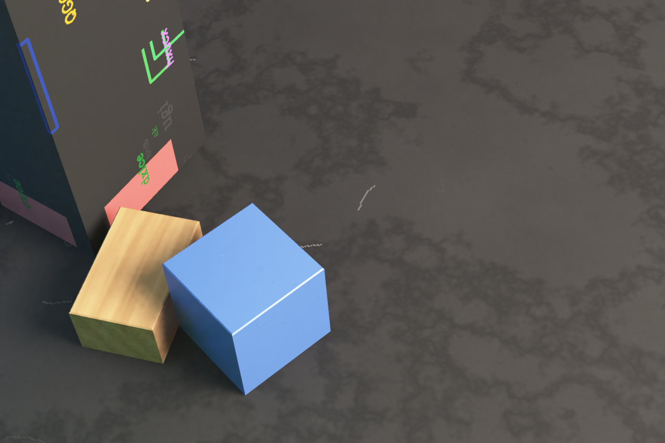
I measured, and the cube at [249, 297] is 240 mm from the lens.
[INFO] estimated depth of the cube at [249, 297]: 240 mm
